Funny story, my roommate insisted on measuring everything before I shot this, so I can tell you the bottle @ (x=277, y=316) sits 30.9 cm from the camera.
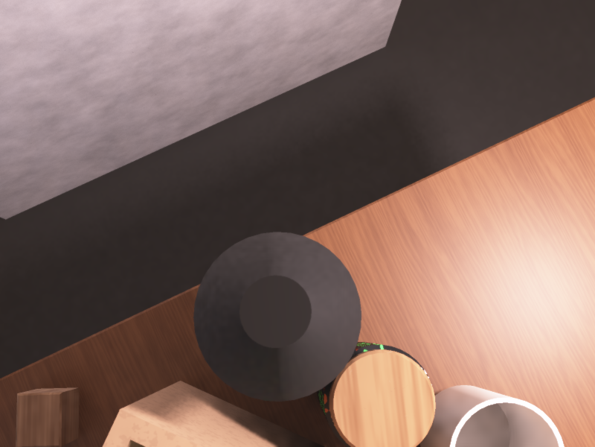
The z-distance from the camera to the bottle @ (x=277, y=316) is 30.9 cm.
